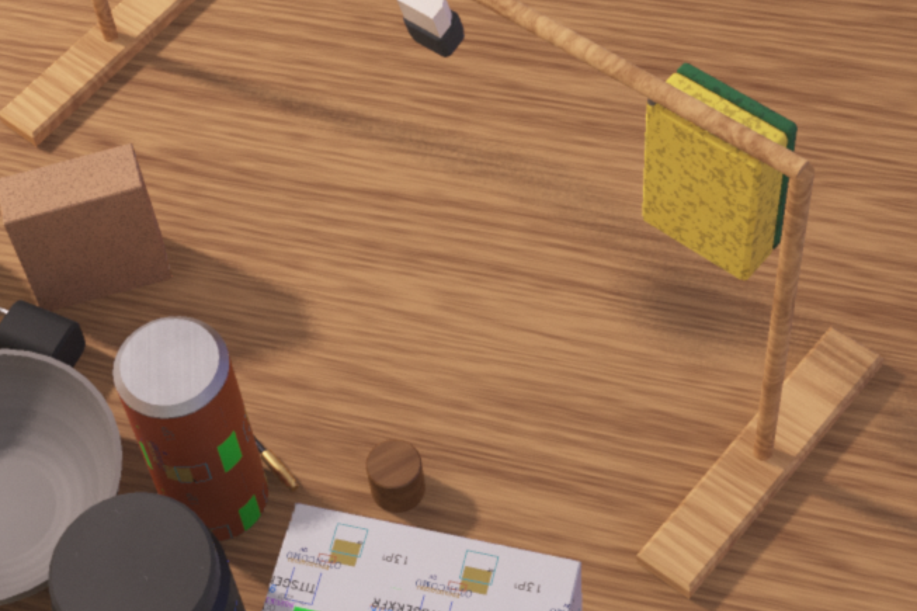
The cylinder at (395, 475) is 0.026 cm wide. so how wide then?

I think there's been a mix-up: it looks like 0.026 m, not 0.026 cm.

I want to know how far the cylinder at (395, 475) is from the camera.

0.957 m

